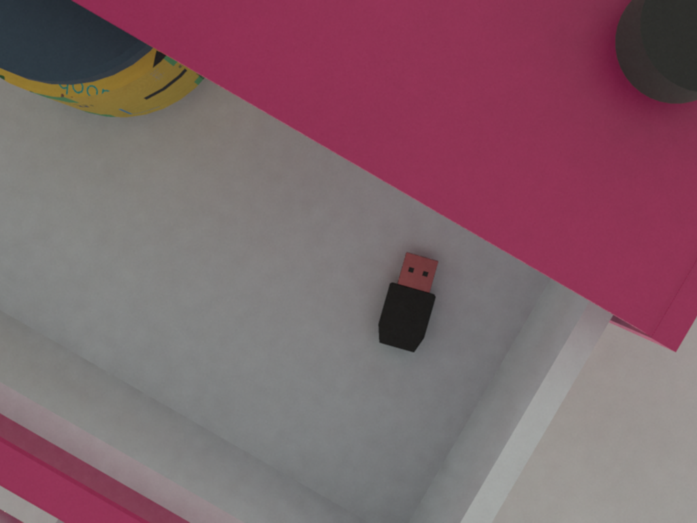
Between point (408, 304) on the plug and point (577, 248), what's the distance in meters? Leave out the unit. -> 0.138
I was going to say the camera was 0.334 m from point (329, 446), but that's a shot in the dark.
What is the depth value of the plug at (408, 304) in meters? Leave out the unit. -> 0.536
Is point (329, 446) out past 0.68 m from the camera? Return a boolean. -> false
